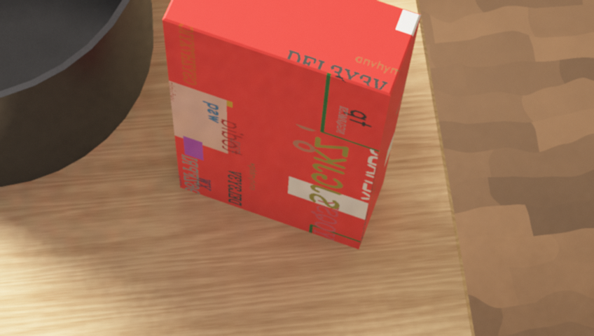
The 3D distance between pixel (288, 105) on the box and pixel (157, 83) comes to 0.161m.
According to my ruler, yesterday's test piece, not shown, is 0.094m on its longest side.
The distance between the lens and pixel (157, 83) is 0.714m.
